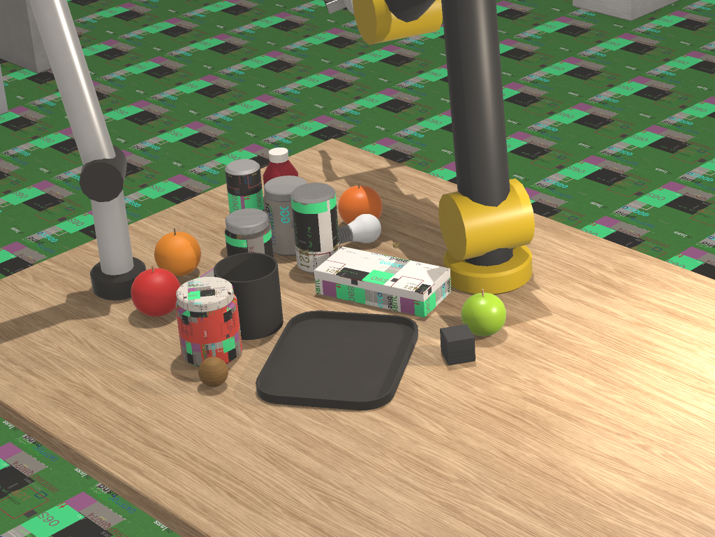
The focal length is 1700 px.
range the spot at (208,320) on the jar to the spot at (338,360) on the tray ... 0.18 m.
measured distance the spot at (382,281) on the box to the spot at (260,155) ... 2.33 m.
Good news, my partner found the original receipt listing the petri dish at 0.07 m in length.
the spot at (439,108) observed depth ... 4.92 m.
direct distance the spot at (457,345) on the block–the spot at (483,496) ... 0.31 m.
